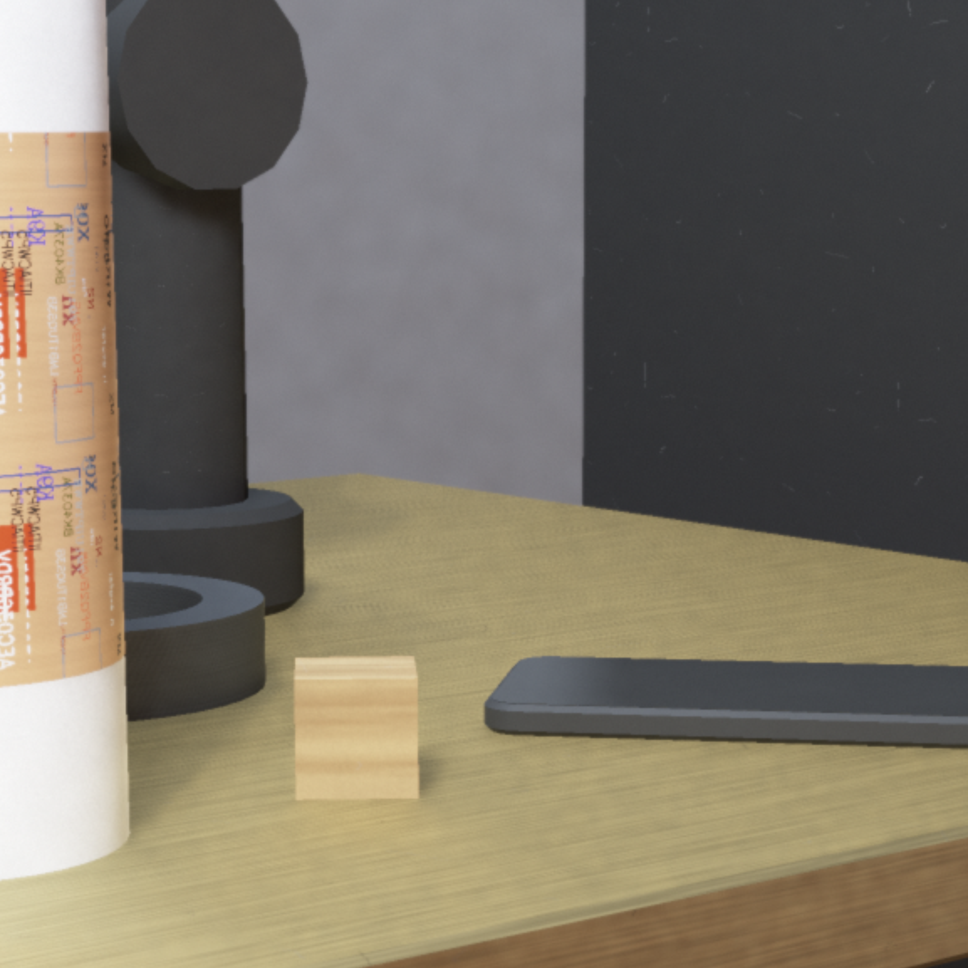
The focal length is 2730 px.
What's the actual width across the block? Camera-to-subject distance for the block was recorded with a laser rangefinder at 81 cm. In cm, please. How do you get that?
Distance from the camera = 81.0 cm (as stated)
Edge pixels: (296, 728), (417, 726)
Size in the image = √((417 - 296)² + (728 - 726)²) = 121 px
Actual size = distance from the camera · size in the image / focal length = 81.0 · 121 / 2730 = 3.6 cm
